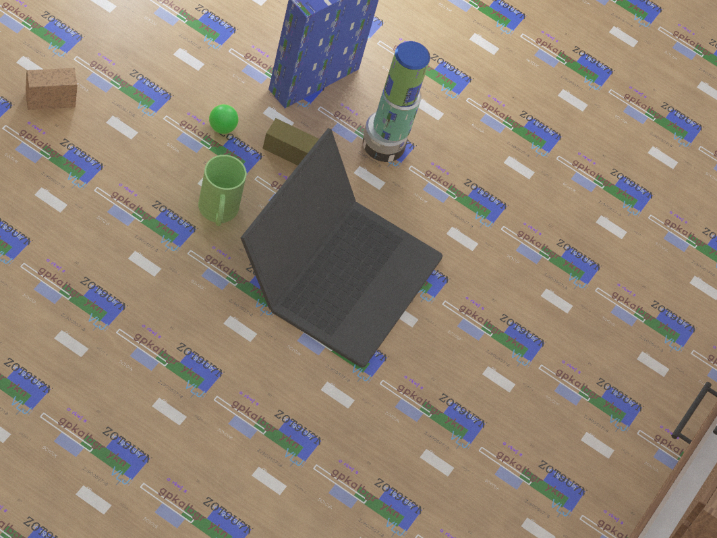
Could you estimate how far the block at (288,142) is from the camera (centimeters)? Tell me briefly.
Estimated at 376 cm.
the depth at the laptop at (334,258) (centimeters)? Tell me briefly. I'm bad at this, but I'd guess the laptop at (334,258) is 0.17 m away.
Roughly 368 cm from the viewpoint.
